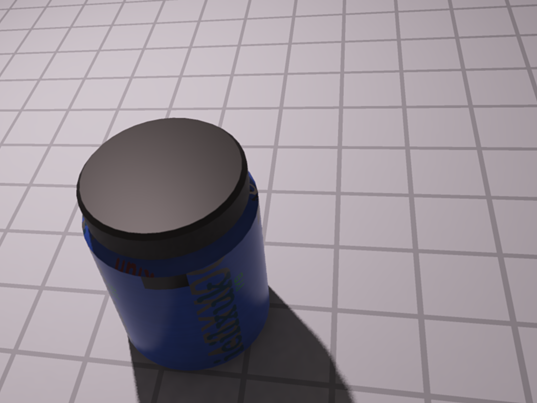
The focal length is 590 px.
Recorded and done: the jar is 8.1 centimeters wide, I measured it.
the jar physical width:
8.1 centimeters
